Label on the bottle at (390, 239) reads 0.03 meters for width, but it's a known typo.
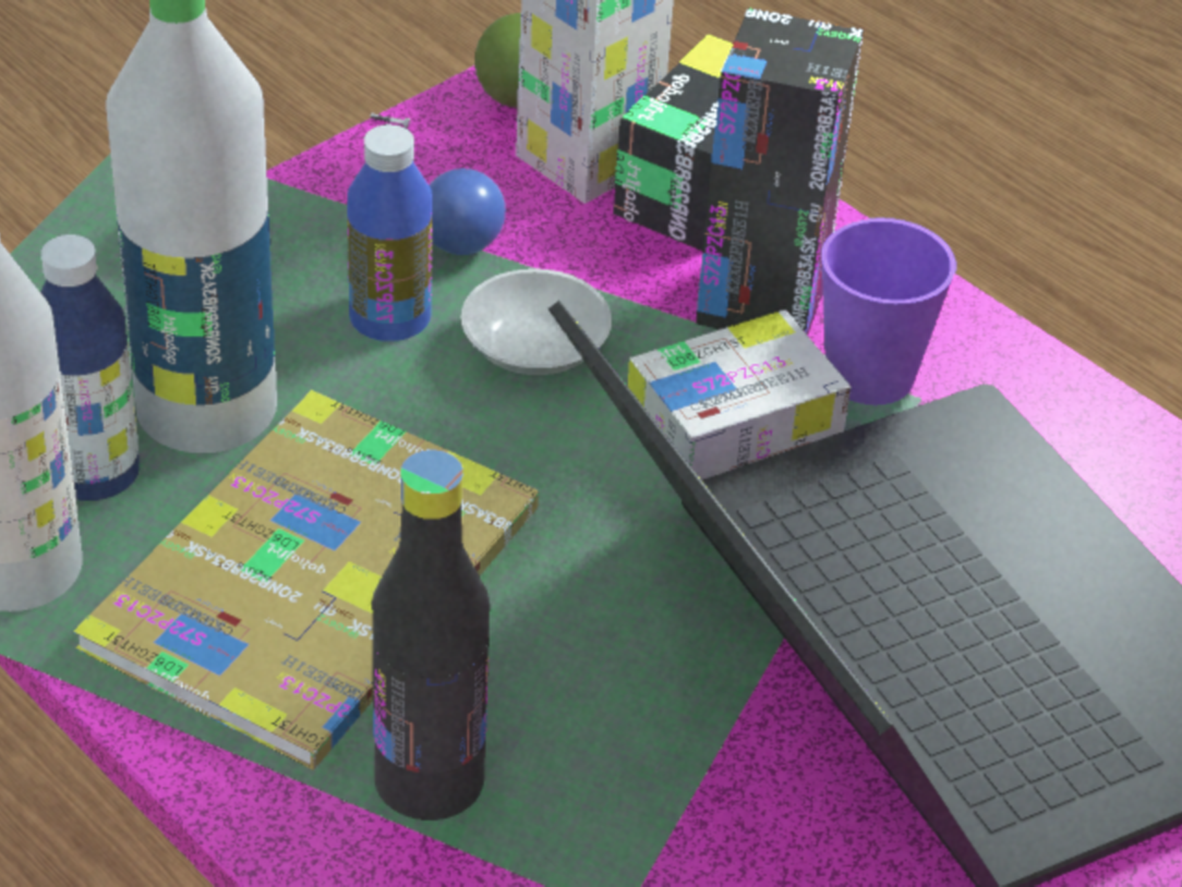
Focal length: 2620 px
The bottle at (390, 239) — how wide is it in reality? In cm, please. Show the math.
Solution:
Distance from the camera: about 162.6 cm
Edge pixels: (348, 233), (431, 233)
Span in the image = 431 - 348 = 83 px
Physical span = distance from the camera * span in the image / focal length = 162.6 * 83 / 2620 = 5.2 cm
